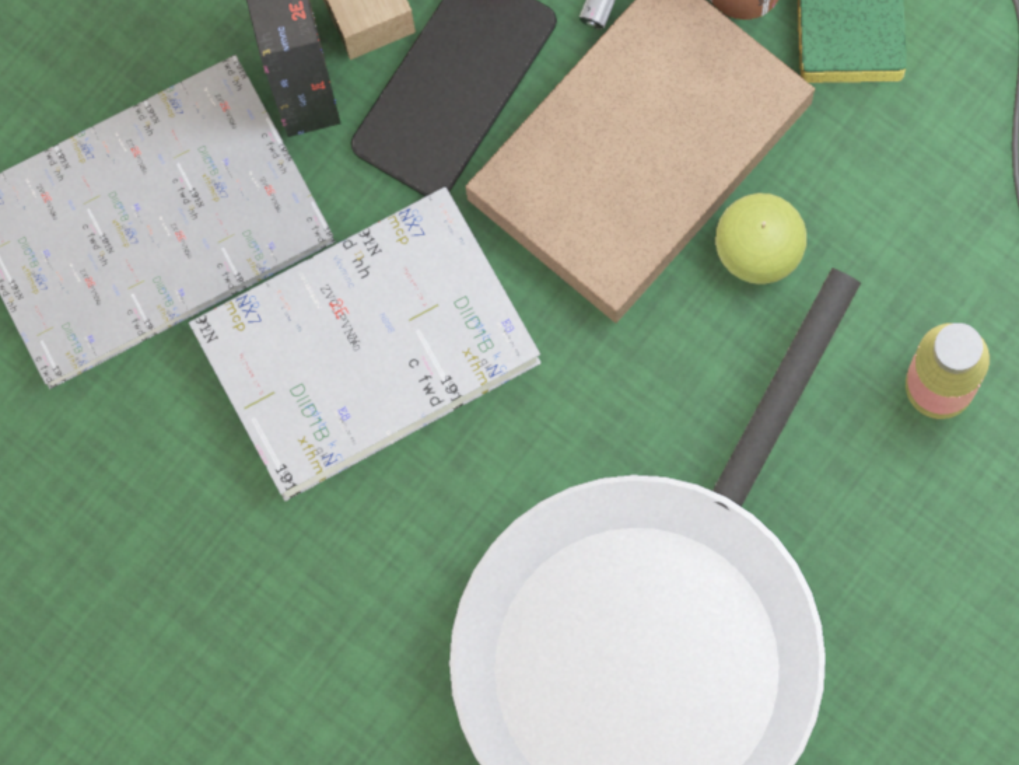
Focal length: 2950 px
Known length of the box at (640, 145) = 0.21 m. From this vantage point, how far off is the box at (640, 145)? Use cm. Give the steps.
True size = 21.0 cm (given)
Endpoints: (539, 257), (740, 29)
Size in pixels = √((740 − 539)² + (257 − 29)²) = 304 px
Depth = focal length × true size / size in pixels = 2950 × 21.0 / 304 = 203.8 cm
